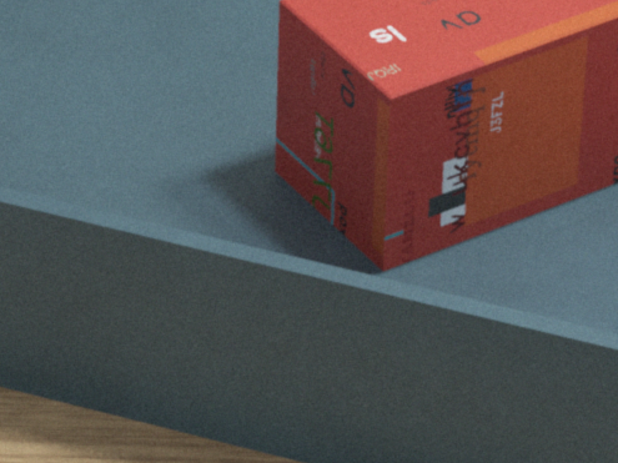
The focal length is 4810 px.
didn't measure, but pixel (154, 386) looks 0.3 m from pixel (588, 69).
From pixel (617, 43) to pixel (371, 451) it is 0.2 m.
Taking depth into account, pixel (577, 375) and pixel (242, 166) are 0.2 m apart.
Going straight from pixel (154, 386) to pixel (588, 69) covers 0.2 m.
